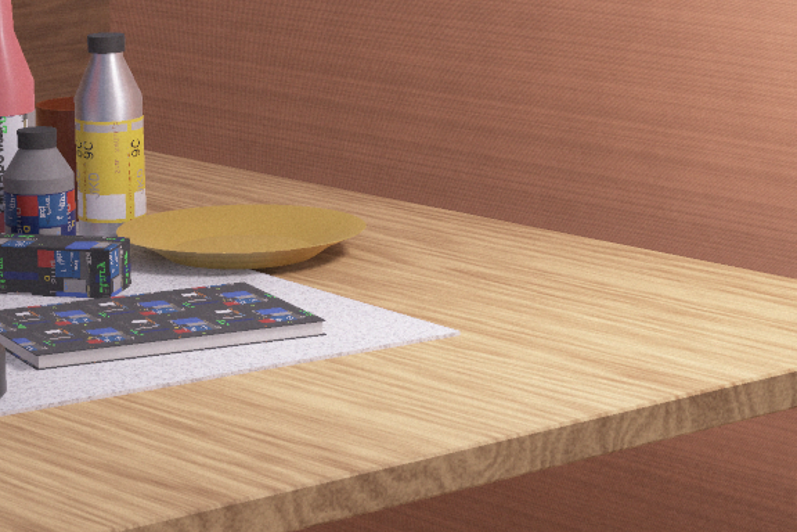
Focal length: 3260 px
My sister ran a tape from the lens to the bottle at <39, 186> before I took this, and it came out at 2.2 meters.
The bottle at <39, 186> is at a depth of 2.2 meters.
